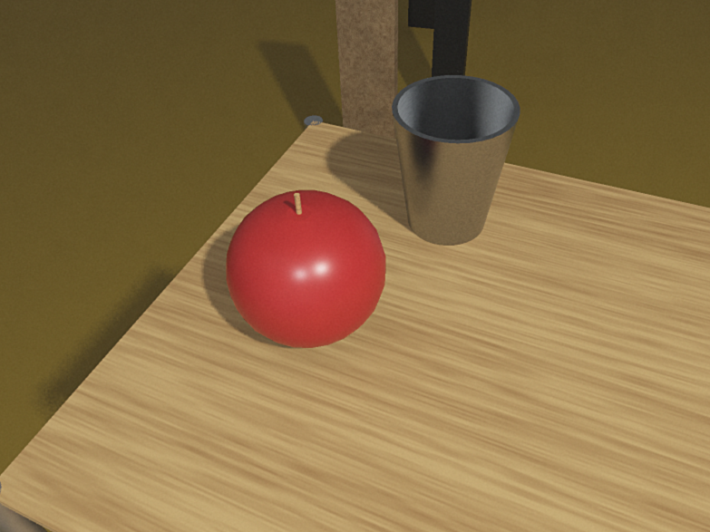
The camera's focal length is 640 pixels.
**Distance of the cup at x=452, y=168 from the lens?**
31.8 centimeters.

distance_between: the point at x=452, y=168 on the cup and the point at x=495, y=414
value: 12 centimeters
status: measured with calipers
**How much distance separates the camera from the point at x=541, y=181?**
40.1 centimeters.

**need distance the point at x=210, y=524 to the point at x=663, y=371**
21.4 centimeters.

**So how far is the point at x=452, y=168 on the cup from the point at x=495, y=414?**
12 centimeters.

